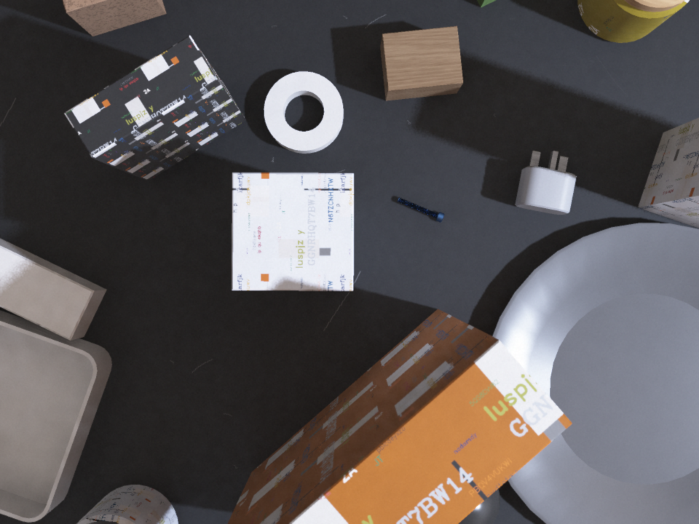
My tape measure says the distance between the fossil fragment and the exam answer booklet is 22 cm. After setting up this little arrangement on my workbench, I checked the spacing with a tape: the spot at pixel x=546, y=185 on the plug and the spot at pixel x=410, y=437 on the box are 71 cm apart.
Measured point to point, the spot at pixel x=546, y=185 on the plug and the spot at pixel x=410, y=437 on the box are 71 cm apart.
